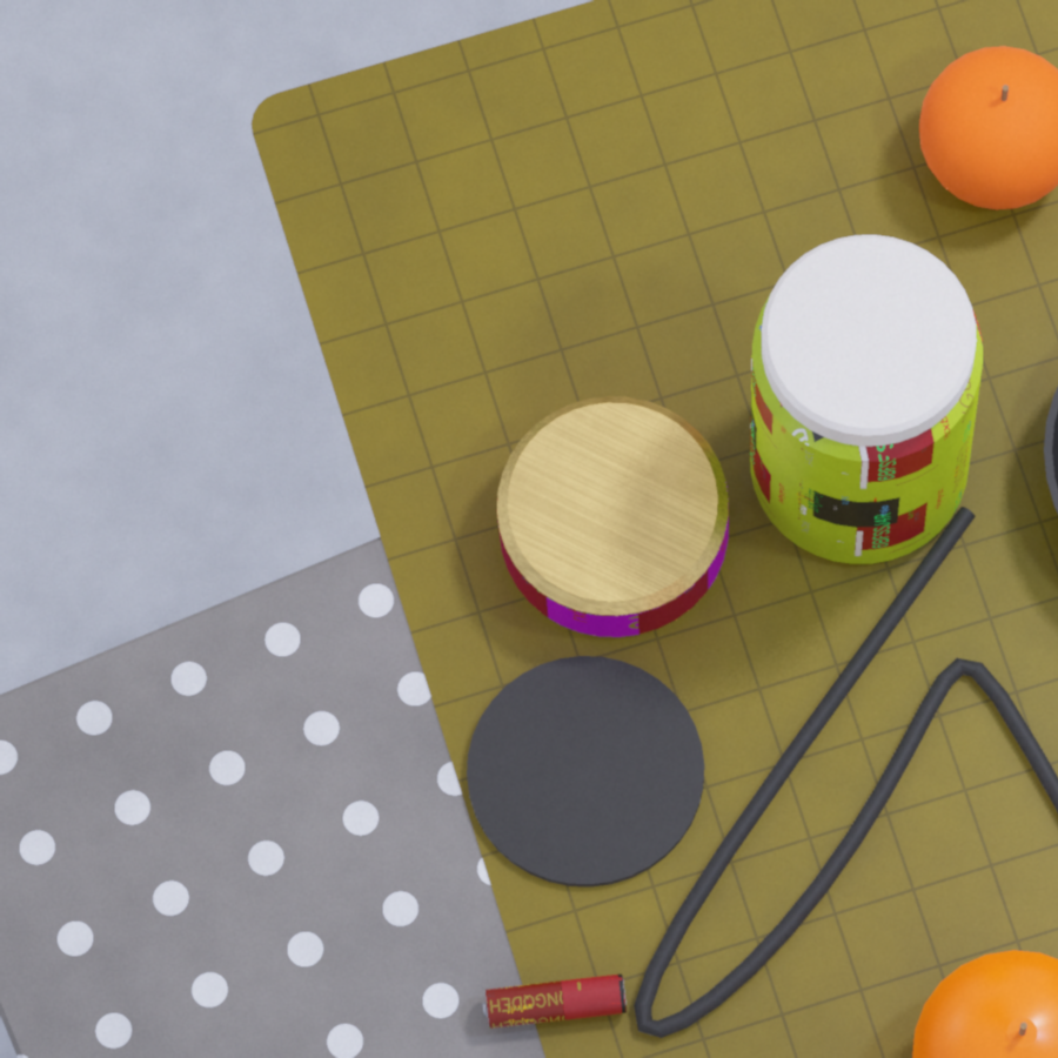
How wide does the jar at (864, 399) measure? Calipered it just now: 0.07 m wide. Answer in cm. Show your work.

True span ≈ 7.0 cm (your figure)
No estimate is needed, so the answer is 7.0 cm.
